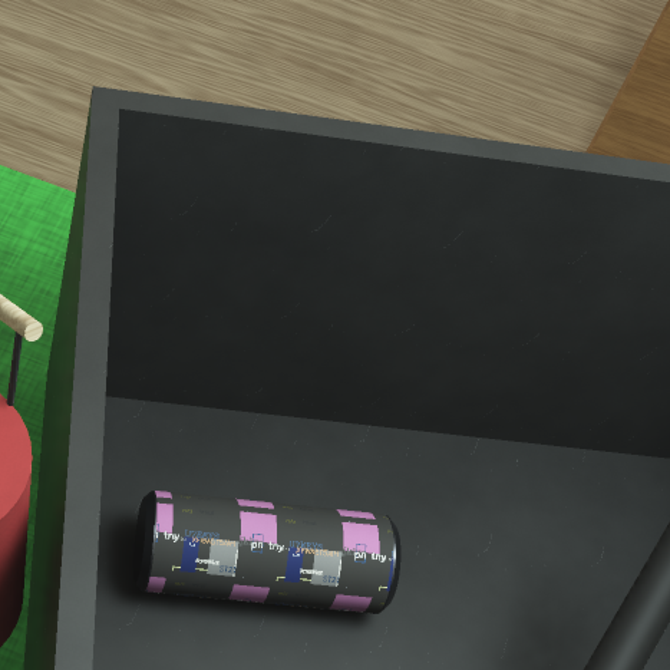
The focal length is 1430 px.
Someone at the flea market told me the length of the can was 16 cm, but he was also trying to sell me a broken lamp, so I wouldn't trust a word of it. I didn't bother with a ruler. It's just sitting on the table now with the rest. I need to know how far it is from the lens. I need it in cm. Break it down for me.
Physical span ≈ 13.6 cm
Endpoints: (134, 539), (399, 566)
Span in the image = √((399 − 134)² + (566 − 539)²) = 266 px
Depth = focal length × physical span ÷ span in the image = 1430 × 13.6 ÷ 266 = 73.1 cm
